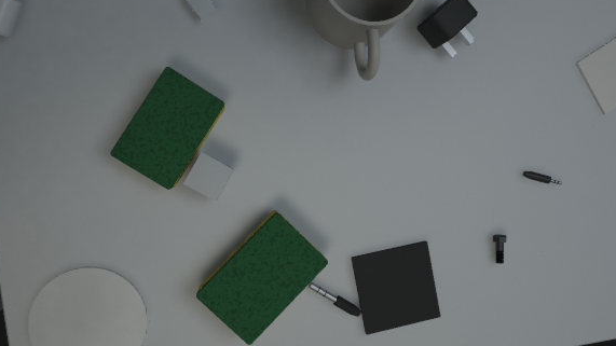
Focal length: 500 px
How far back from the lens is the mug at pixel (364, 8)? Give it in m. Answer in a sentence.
The mug at pixel (364, 8) sits about 0.467m away.
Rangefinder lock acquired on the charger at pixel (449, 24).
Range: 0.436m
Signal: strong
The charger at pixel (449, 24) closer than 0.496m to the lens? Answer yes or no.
Yes.
